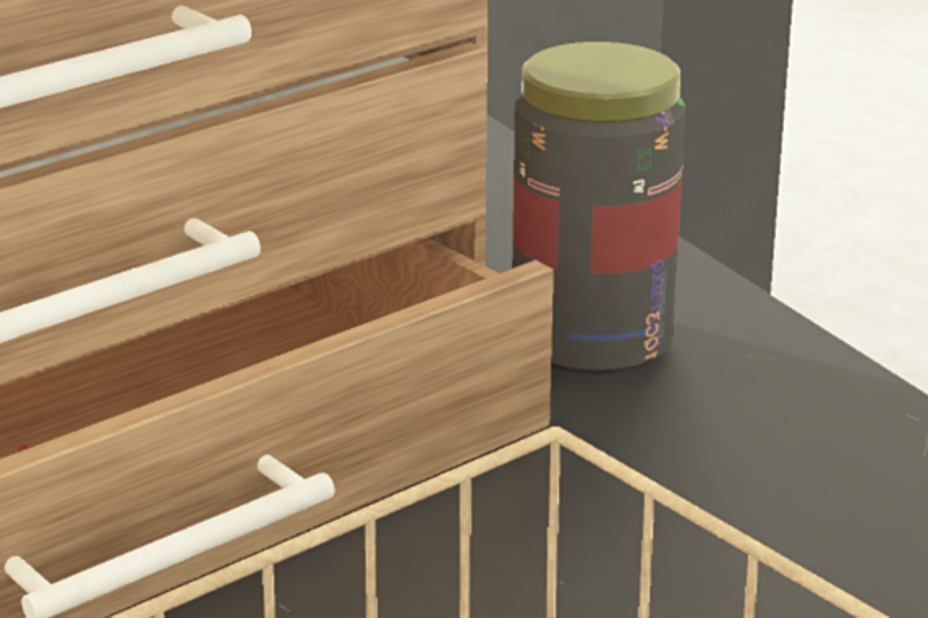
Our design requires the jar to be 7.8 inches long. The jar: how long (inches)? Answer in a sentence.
The span of the jar along its longest direction is 6.5 inches.

